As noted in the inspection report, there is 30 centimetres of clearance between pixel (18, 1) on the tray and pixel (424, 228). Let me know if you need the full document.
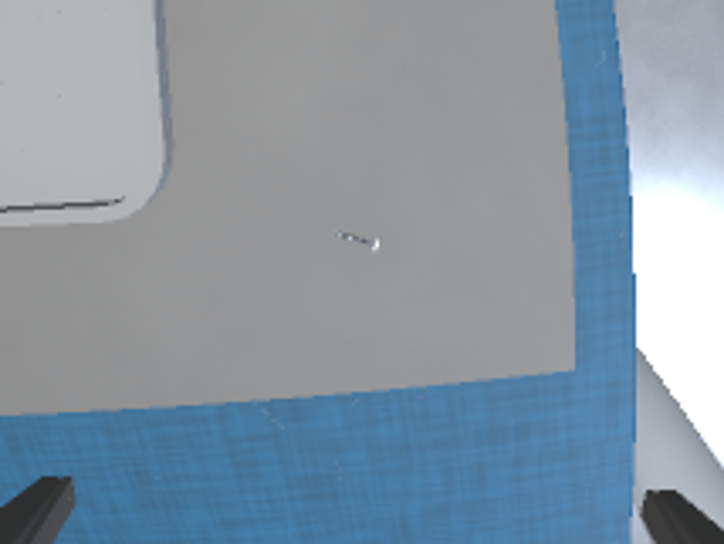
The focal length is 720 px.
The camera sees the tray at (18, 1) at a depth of 40.5 centimetres.
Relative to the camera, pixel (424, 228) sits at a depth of 44.6 centimetres.
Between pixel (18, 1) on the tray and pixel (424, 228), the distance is 30 centimetres.
